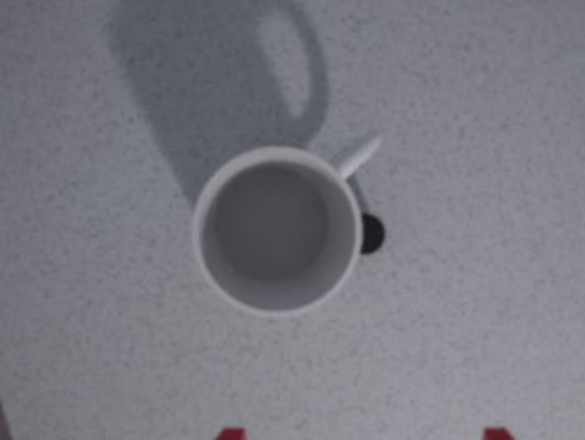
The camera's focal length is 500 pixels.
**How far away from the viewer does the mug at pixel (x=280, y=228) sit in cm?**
31.2cm.

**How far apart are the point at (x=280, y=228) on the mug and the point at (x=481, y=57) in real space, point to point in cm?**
18.1cm.

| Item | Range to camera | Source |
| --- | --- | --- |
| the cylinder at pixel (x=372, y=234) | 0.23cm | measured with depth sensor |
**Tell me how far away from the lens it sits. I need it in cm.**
About 29.5cm, going by the photo. Is 0.23cm a typo?

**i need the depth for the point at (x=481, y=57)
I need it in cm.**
32.1cm.

